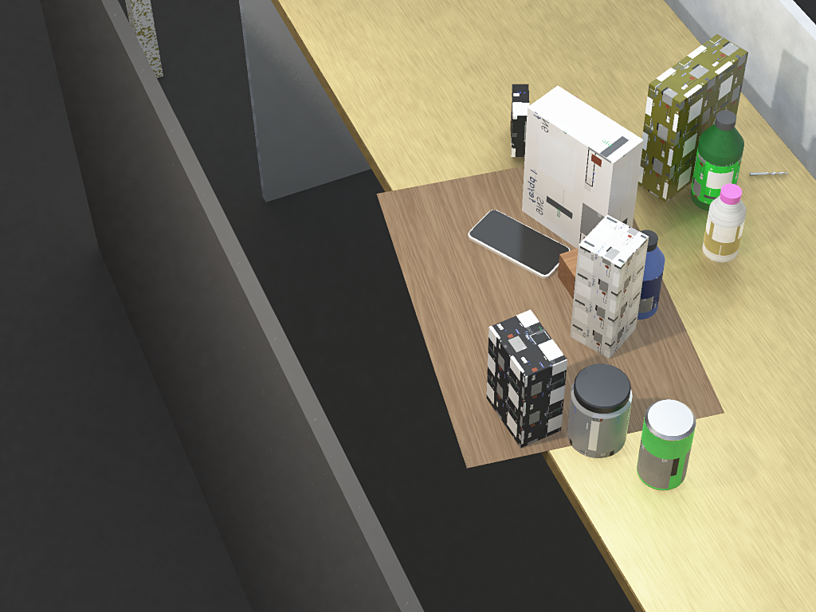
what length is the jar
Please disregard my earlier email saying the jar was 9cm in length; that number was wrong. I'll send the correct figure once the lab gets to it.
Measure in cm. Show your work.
Distance from the camera: about 218.5 cm
Endpoints: (594, 457), (604, 364)
Span in the image = sqrt((604 - 594)^2 + (457 - 364)^2) = 94 px
Focal length: about 1640 px
Physical span = distance from the camera * span in the image / focal length = 218.5 * 94 / 1640 = 12.5 cm
